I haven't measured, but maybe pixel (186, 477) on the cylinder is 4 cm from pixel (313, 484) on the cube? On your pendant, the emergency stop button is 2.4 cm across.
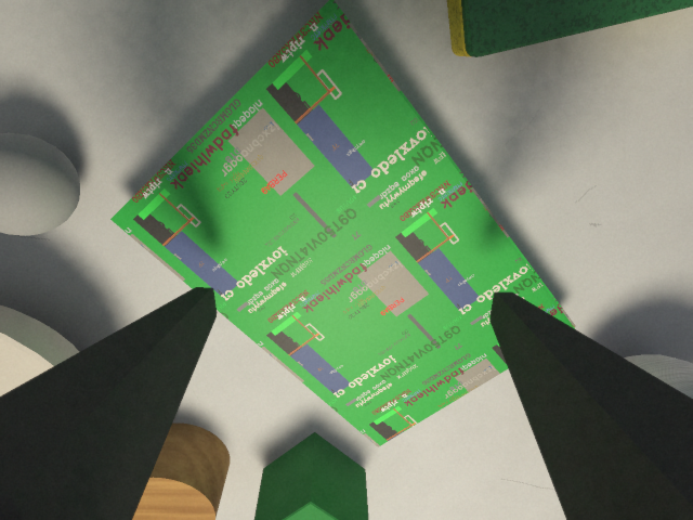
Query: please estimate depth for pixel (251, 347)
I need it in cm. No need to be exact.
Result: The camera sees pixel (251, 347) at a depth of 23 cm.
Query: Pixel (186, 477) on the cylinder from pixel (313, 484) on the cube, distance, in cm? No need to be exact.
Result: From pixel (186, 477) on the cylinder to pixel (313, 484) on the cube it is 7 cm.
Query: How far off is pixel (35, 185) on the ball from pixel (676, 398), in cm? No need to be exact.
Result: Going straight from pixel (35, 185) on the ball to pixel (676, 398) covers 21 cm.
